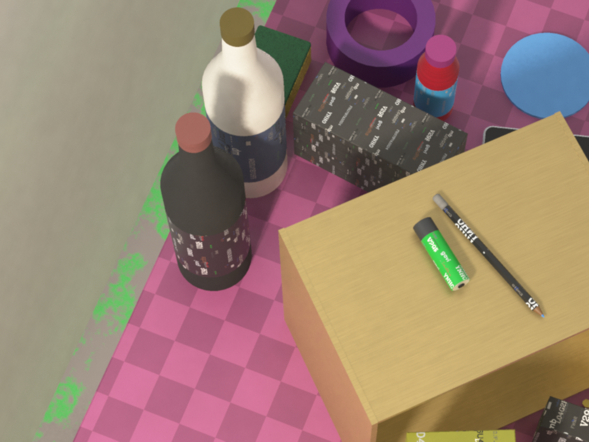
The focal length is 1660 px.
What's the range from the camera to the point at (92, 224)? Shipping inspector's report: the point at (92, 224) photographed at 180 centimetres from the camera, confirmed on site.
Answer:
180 centimetres
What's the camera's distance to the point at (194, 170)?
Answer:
around 119 centimetres
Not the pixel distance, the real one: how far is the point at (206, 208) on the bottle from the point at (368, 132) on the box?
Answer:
around 18 centimetres
